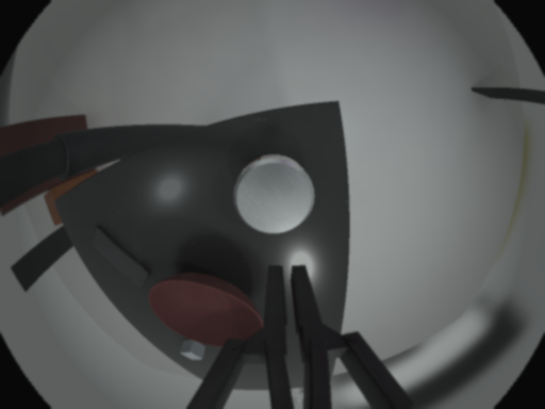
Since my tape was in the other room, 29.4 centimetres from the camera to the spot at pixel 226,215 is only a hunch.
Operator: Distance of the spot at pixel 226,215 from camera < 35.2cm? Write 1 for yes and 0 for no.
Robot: 1
